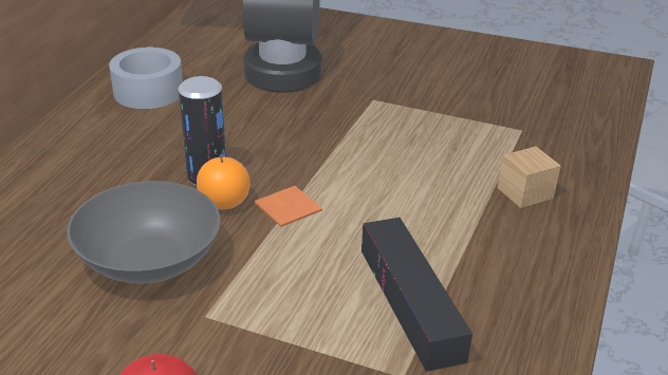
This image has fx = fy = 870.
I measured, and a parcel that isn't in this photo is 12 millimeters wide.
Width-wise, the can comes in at 51 millimeters.
